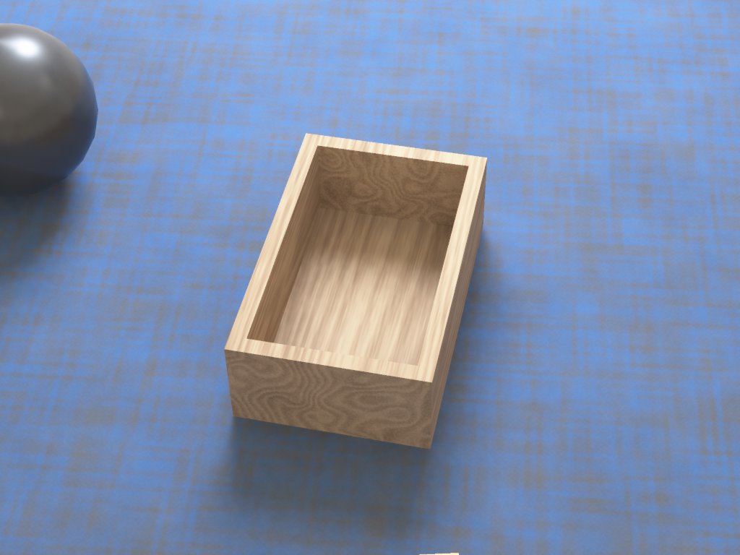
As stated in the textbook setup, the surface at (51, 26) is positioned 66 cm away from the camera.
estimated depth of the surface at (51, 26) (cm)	66
